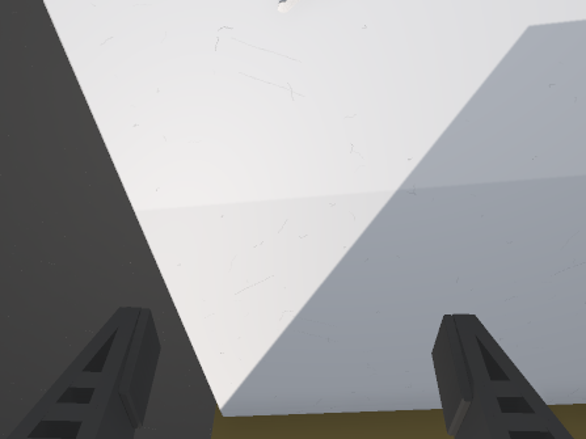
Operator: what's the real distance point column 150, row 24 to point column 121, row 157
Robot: 11.3 centimeters
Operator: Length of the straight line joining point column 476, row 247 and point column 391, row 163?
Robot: 12.1 centimeters
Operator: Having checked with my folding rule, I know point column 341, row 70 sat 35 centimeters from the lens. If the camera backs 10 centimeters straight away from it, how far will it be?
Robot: 45 centimeters
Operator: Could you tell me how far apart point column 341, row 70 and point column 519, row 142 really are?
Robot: 14.3 centimeters
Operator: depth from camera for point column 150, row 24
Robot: 33.2 centimeters
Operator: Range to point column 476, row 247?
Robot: 45.9 centimeters
